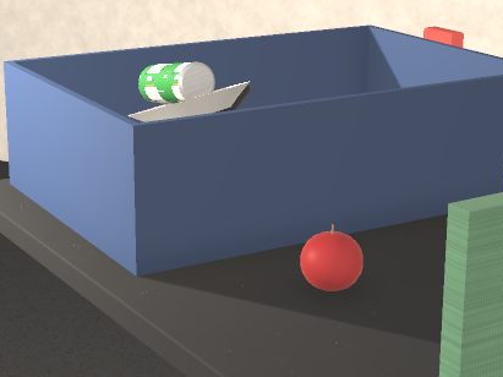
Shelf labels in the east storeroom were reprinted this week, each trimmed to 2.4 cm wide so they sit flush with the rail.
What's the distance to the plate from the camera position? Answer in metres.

~1.5 meters.

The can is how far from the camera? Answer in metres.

~1.56 meters.

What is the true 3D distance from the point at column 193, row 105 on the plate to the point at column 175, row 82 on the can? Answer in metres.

~0.07 meters.

